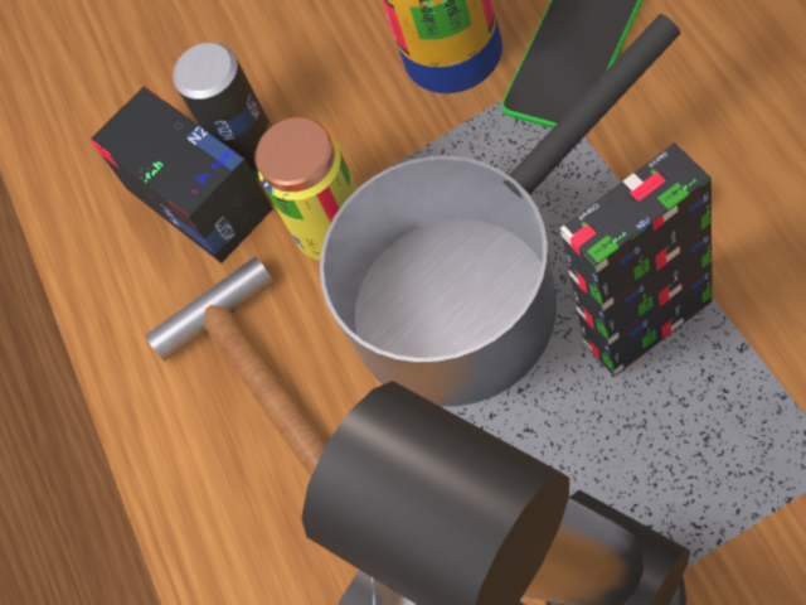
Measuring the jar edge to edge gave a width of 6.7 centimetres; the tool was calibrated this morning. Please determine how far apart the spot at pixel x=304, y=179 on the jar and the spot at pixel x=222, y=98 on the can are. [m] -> Around 0.118 meters.
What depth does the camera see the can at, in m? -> Around 1.168 meters.
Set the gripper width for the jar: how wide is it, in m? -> 0.067 meters.
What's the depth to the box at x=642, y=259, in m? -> Around 0.994 meters.
